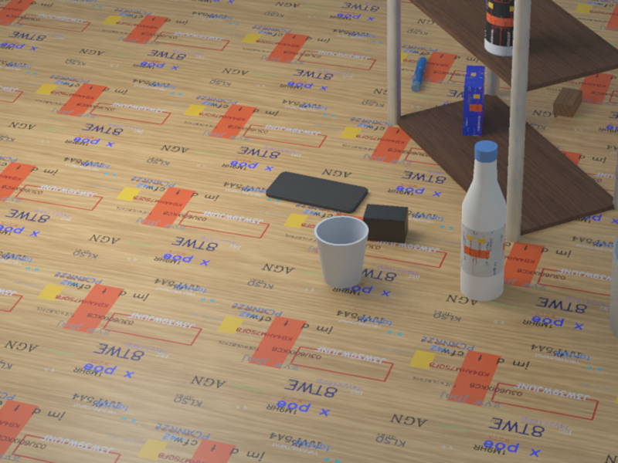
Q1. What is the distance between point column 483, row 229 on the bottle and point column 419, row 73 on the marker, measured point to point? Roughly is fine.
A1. 2 feet

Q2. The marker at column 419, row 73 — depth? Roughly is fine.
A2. 10 feet

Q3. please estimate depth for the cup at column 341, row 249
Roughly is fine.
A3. 8 feet

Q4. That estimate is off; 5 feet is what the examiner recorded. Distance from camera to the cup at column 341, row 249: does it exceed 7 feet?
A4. no

